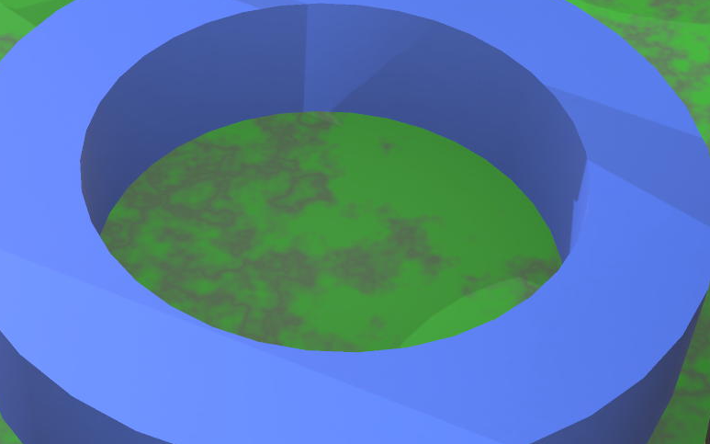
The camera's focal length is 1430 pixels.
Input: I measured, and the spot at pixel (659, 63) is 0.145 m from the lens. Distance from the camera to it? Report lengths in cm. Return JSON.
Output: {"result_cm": 14.5}
